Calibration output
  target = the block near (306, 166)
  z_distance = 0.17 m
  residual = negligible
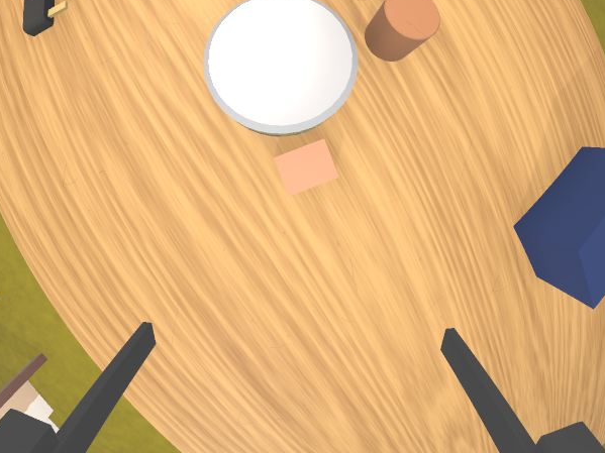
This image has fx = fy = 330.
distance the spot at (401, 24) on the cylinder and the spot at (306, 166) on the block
0.089 m

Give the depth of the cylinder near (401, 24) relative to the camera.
0.131 m

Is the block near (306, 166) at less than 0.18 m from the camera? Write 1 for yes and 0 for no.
1

